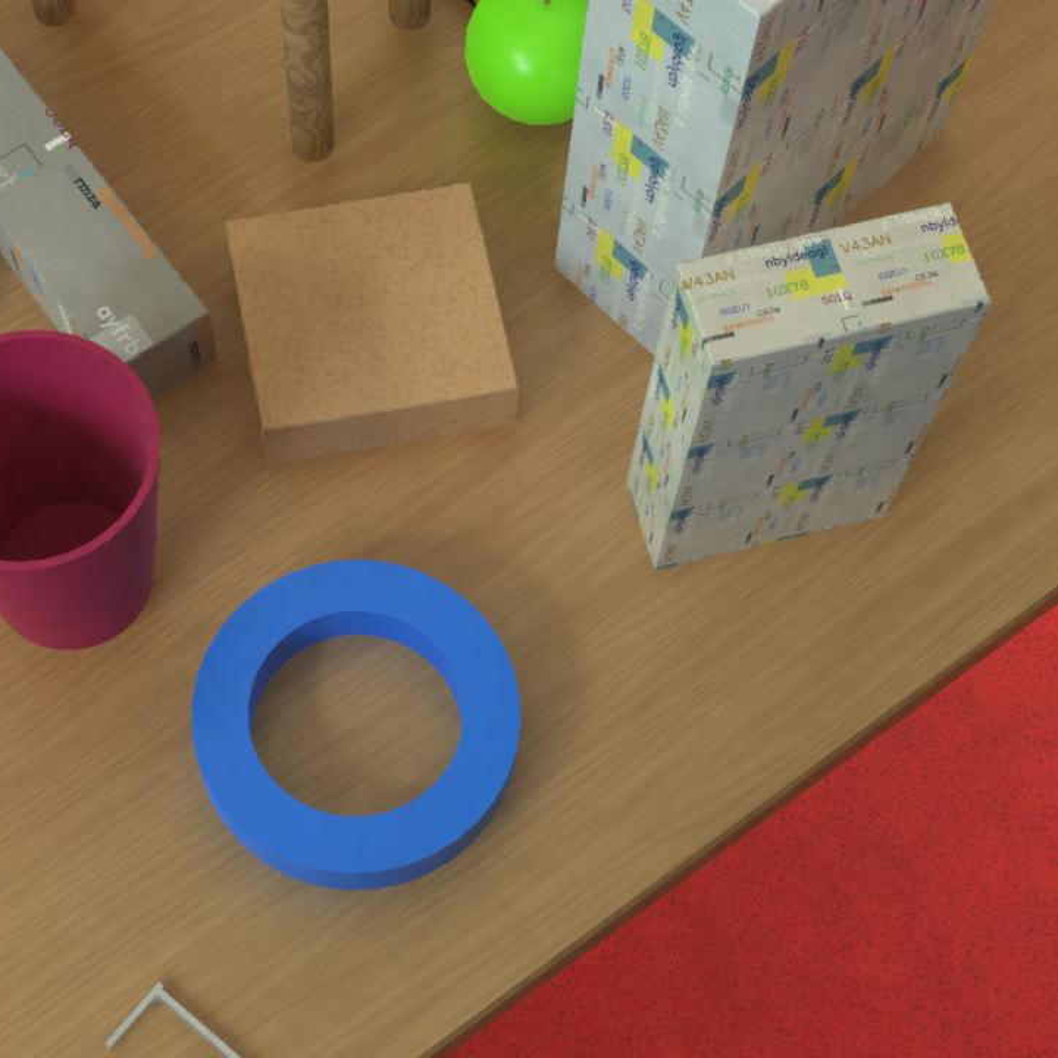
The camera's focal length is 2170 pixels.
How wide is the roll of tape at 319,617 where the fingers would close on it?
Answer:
11.5 centimetres.
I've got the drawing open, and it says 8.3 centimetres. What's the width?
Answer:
8.3 centimetres.
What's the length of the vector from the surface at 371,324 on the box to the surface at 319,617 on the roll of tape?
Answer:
8.5 centimetres.
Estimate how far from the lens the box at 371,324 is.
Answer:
59.1 centimetres.
